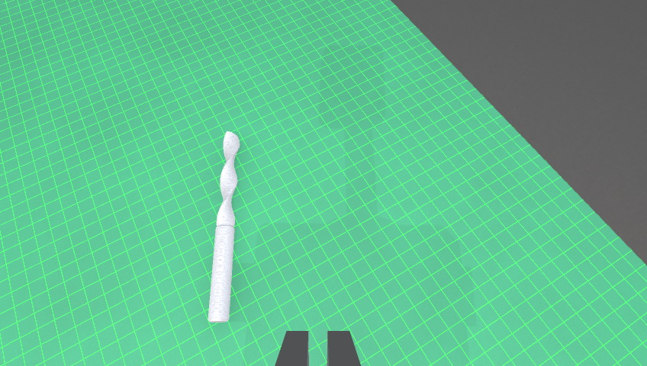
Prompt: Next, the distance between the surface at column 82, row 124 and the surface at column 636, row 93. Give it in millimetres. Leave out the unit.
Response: 1334

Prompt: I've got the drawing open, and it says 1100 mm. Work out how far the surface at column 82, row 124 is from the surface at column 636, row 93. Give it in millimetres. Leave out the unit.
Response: 1100

